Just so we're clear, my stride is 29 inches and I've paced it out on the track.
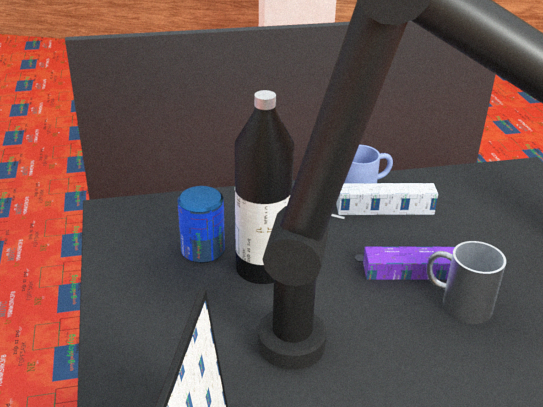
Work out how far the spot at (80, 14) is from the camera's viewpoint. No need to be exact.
about 151 inches

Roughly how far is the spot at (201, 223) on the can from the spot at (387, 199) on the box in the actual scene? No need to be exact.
about 14 inches

